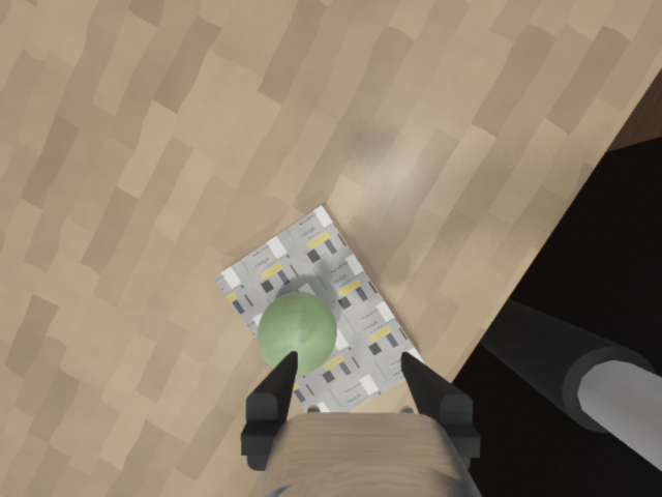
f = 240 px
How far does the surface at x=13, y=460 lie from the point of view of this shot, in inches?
11.3 inches

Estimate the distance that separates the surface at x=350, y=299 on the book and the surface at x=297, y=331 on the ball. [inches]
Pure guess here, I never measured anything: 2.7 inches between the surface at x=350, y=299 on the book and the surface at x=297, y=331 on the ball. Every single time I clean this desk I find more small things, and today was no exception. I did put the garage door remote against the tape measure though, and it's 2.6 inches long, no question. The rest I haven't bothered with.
3 inches

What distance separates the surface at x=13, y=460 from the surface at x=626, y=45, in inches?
31.6 inches

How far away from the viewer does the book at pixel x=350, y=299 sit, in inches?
9.1 inches

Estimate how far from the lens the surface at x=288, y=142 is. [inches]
9.5 inches

